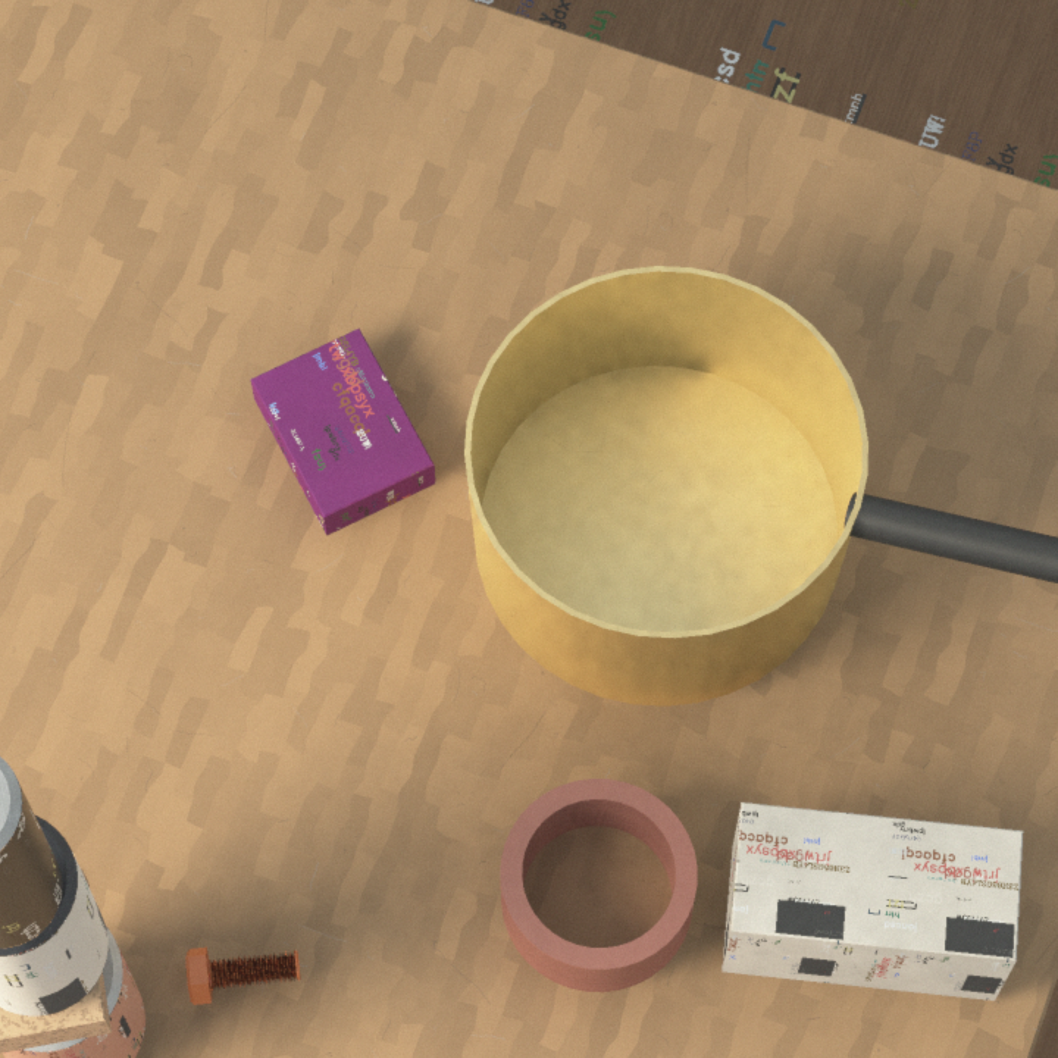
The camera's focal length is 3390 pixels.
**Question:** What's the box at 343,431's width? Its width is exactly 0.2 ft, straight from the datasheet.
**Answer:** 0.2 ft

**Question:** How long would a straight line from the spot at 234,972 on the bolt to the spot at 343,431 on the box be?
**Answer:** About 0.9 ft

